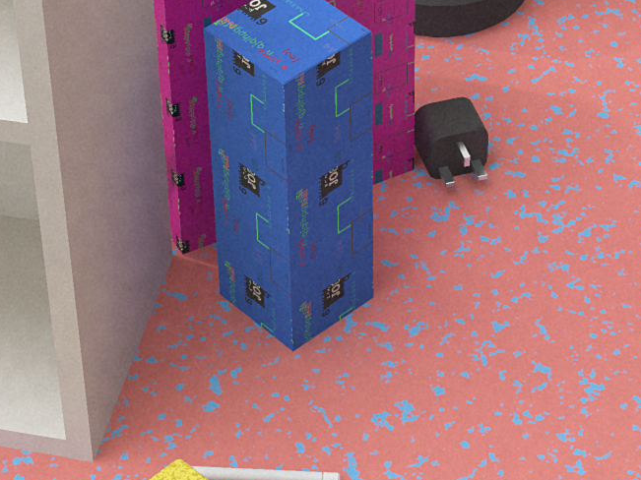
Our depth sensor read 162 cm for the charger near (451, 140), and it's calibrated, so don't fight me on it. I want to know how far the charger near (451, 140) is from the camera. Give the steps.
Distance from the camera ≈ 162.0 cm (as stated)
No estimate is needed, so the answer is 162.0 cm.
